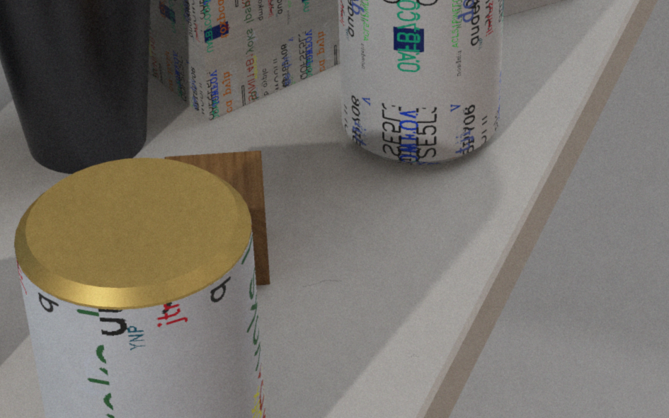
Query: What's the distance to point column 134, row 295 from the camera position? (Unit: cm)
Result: 50.1 centimetres from the camera.
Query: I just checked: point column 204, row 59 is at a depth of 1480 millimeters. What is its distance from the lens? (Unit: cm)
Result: Depth: 148 centimetres.
